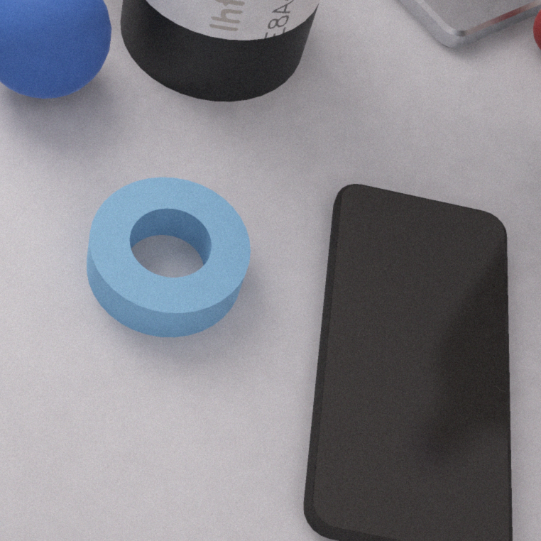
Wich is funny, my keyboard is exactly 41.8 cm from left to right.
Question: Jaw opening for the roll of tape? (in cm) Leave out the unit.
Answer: 6.2

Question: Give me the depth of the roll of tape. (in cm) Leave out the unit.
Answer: 40.3

